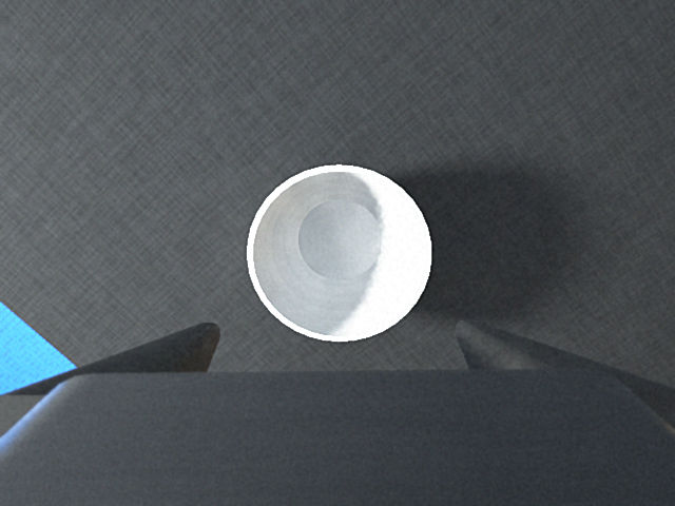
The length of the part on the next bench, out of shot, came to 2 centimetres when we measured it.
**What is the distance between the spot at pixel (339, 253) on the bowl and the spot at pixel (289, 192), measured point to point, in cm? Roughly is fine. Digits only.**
6

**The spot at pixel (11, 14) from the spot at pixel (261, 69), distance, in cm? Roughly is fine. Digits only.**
14

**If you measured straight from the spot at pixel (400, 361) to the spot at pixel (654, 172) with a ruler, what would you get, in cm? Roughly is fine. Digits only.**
20

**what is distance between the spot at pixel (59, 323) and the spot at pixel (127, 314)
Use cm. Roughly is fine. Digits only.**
5

